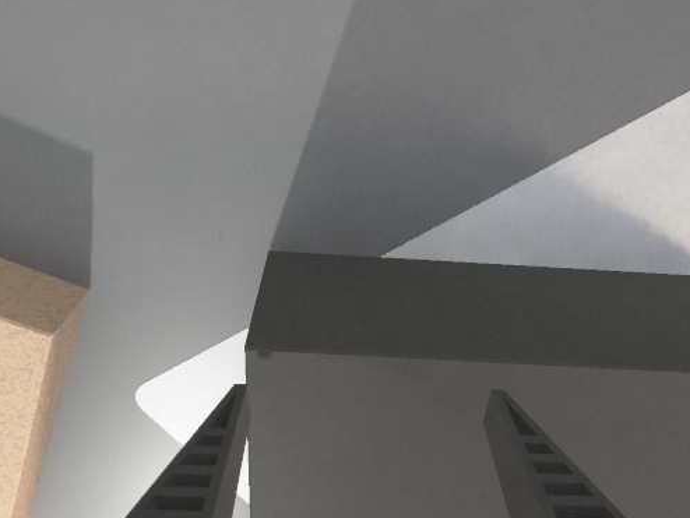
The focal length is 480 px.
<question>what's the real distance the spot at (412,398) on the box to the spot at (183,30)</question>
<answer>The distance is about 13.5 cm.</answer>
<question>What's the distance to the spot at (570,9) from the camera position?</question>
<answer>About 15.3 cm from the camera.</answer>
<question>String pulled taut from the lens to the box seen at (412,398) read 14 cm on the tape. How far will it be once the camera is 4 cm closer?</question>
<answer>Going by the figure you gave, it's 10 cm.</answer>
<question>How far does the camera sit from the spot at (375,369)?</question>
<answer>13.4 cm from the camera.</answer>
